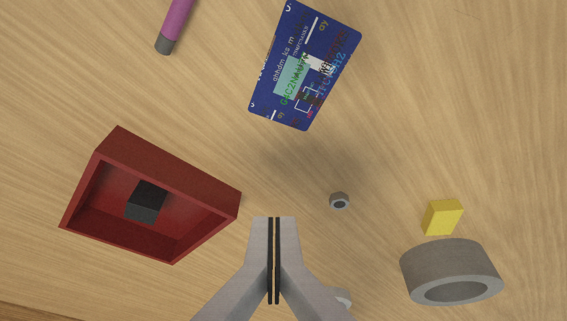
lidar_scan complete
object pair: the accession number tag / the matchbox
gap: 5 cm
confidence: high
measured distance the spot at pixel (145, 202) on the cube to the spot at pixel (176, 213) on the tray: 6 cm
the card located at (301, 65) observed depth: 18 cm
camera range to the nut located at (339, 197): 26 cm
